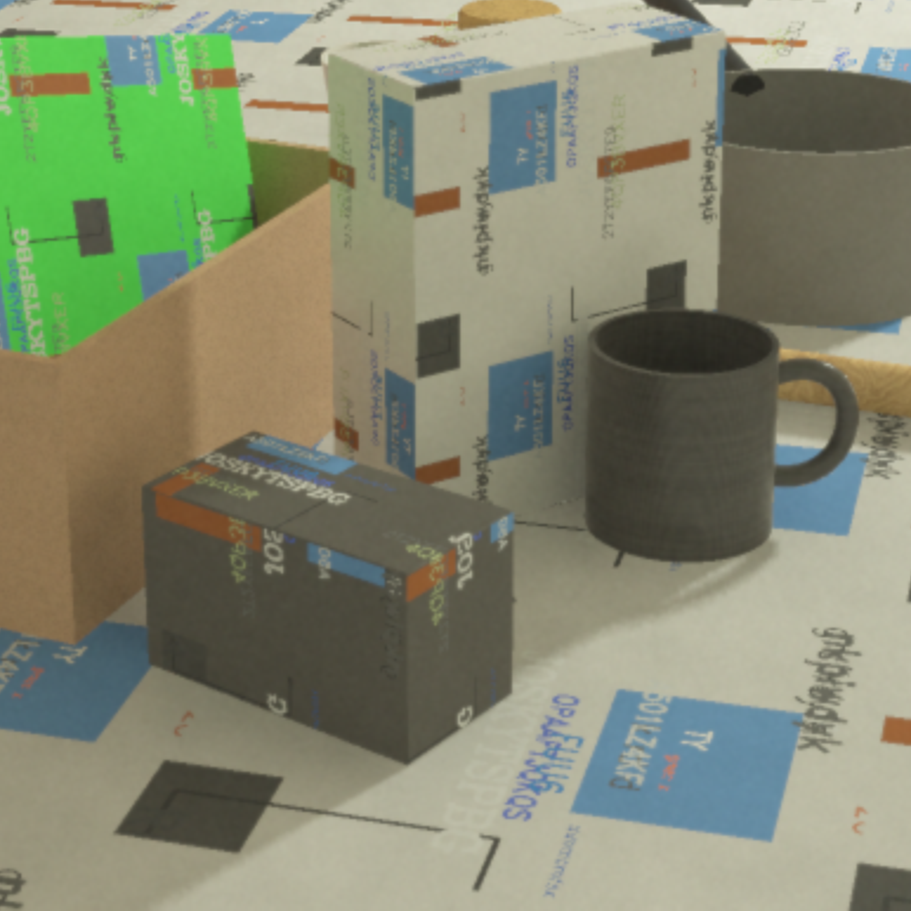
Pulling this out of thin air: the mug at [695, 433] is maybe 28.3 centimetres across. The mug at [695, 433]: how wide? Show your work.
Depth ≈ 109.5 cm
Endpoints: (586, 435), (855, 435)
Apparent size = 855 - 586 = 269 px
Focal length ≈ 2550 px
Actual size = depth * apparent size / focal length = 109.5 * 269 / 2550 = 11.6 cm
